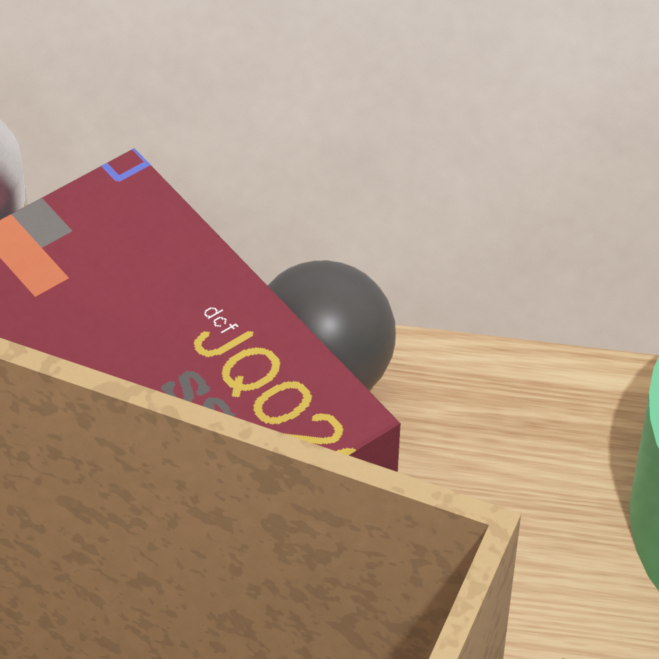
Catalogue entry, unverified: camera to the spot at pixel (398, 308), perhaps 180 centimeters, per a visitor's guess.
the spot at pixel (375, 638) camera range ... 47 centimeters
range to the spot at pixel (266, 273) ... 127.4 centimeters
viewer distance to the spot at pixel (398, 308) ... 128.1 centimeters
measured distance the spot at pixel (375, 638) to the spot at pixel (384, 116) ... 72.3 centimeters
